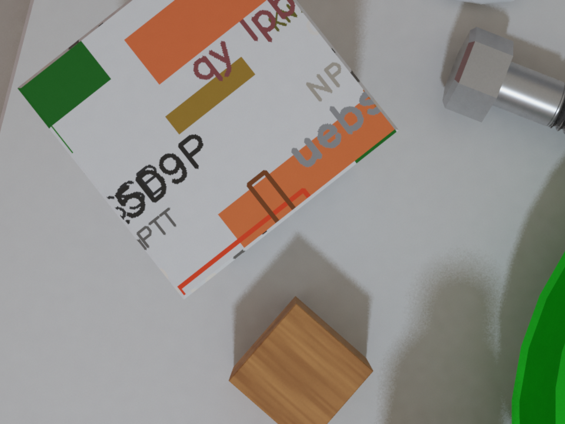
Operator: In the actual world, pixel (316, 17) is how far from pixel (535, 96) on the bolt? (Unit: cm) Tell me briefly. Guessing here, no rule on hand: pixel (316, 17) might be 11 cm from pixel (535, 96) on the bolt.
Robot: It's about 9.8 cm.
